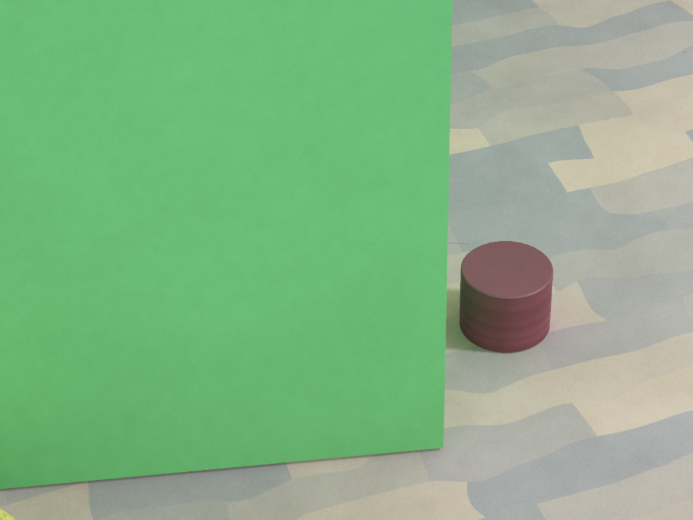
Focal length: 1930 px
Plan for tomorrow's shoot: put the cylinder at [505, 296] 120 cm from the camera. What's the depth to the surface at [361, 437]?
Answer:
64.2 cm
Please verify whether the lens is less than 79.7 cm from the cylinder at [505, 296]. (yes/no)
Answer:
Yes
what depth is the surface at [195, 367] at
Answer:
61.5 cm
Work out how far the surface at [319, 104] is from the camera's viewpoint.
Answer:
55.9 cm
